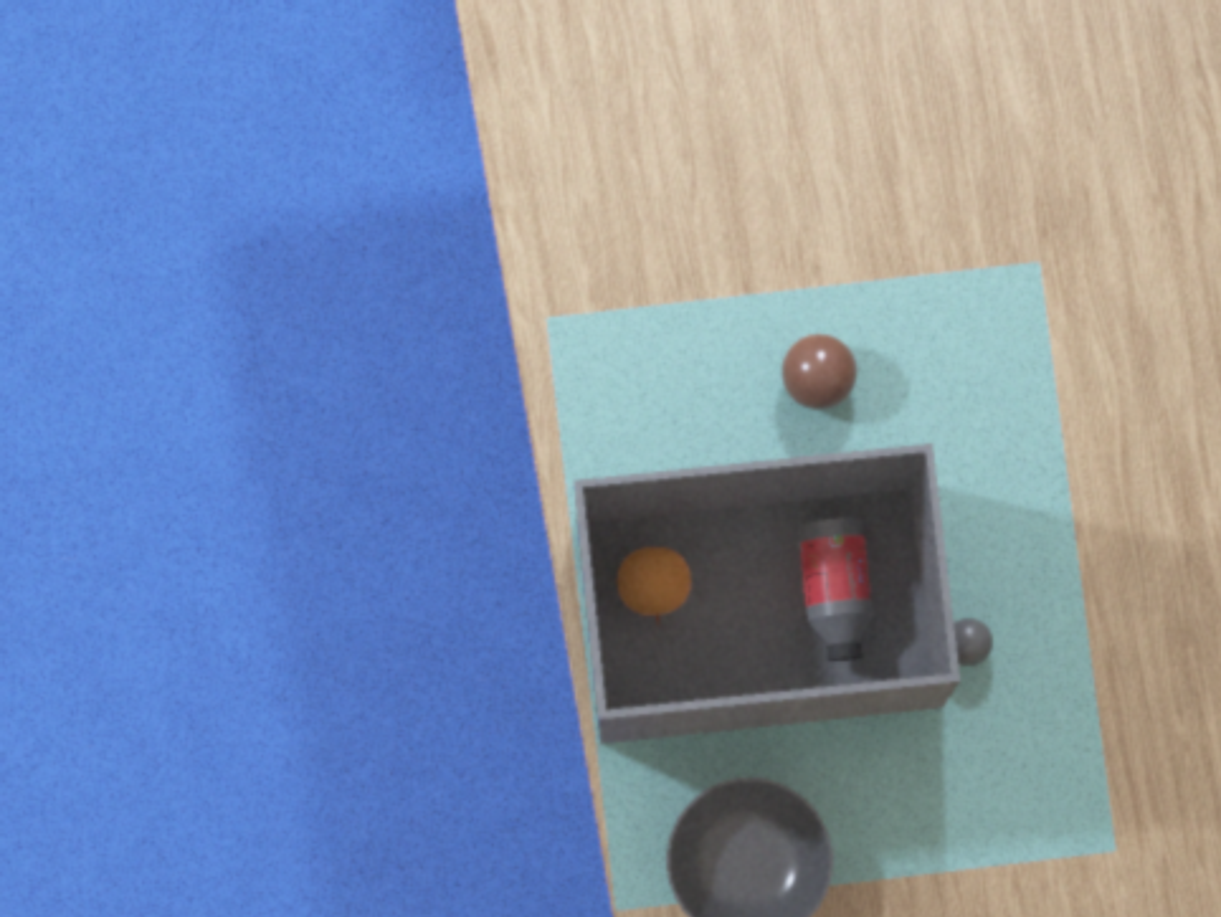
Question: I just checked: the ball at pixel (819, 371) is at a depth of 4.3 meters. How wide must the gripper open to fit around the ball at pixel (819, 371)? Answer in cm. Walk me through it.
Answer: Depth ≈ 430.0 cm (given)
Opposite edges: (781, 372), (857, 372)
Apparent size = 857 - 781 = 76 px
Focal length ≈ 4930 px
Actual size = depth · apparent size / focal length = 430.0 · 76 / 4930 = 6.6 cm
